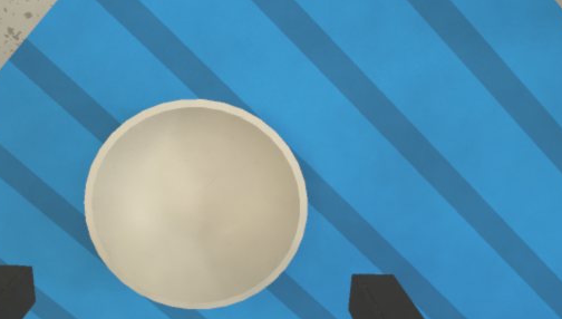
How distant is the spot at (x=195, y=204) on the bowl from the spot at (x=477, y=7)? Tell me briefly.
Around 156 mm, point to point.
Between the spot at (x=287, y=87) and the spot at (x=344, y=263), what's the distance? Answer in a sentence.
My estimate is 95 mm.
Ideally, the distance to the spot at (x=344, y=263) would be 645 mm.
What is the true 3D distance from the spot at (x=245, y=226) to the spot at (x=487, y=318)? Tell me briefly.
Close to 140 mm.
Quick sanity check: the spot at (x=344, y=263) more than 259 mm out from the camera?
no
